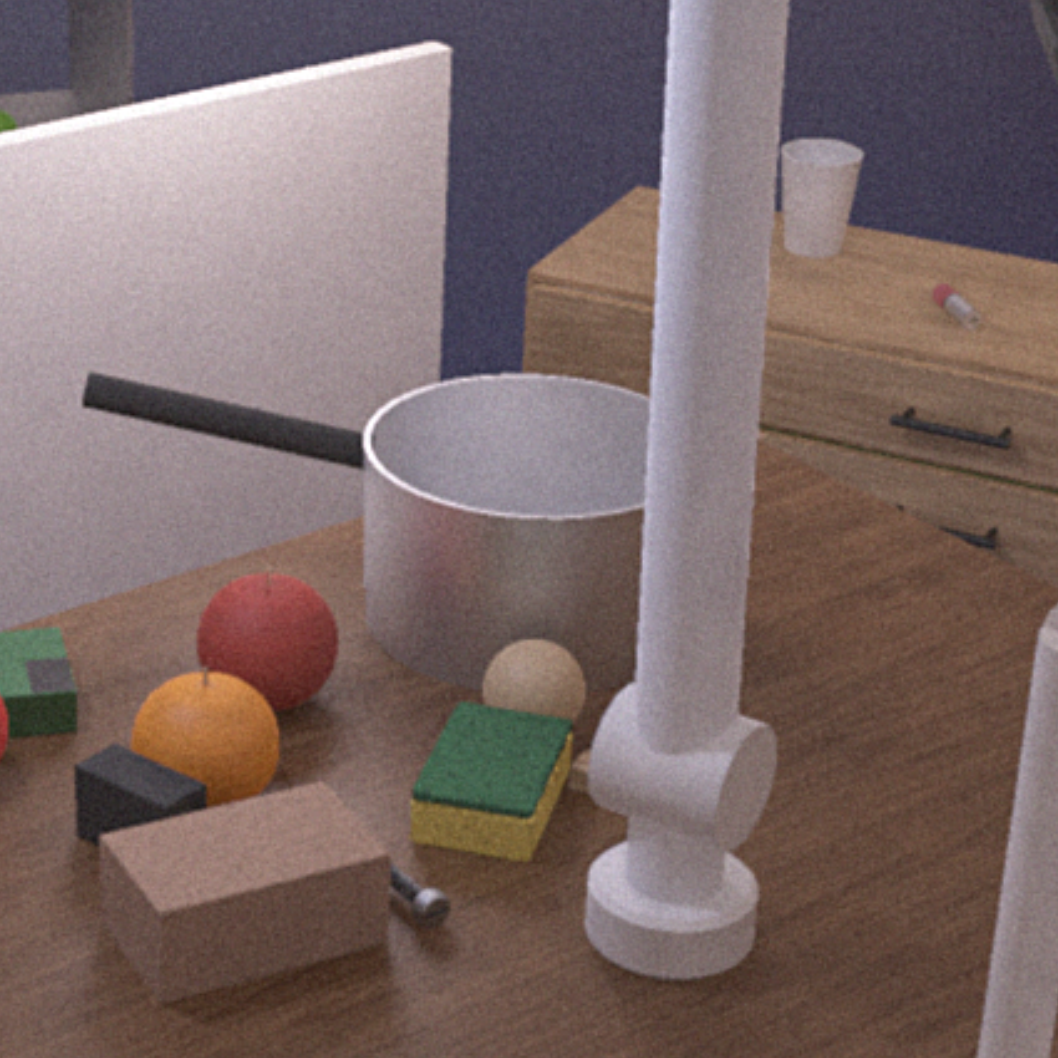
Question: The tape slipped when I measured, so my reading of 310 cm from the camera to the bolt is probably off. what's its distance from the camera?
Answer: approx. 146 cm

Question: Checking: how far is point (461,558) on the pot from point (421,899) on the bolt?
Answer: approx. 26 cm

